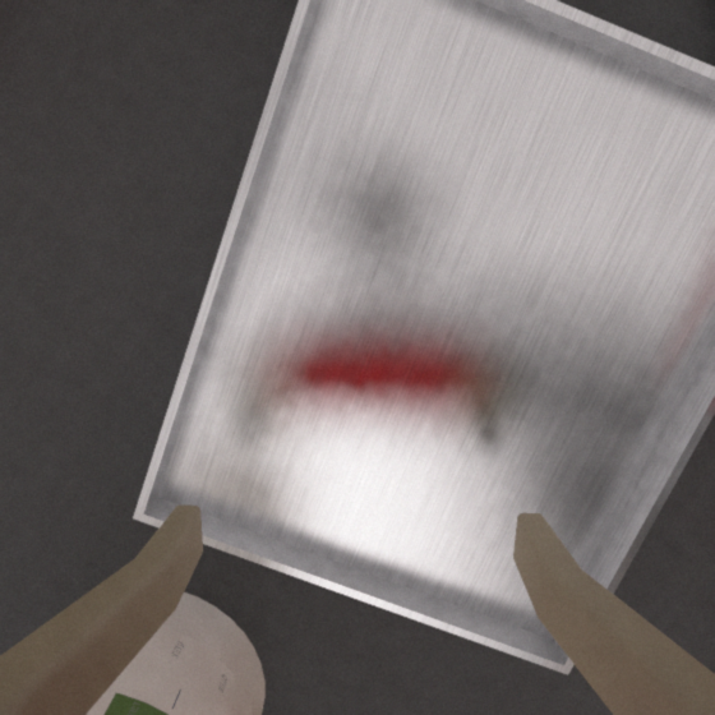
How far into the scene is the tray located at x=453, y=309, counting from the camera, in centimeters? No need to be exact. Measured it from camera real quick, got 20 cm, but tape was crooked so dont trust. 14 cm
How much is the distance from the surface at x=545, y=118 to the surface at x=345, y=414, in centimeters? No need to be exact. 8 cm
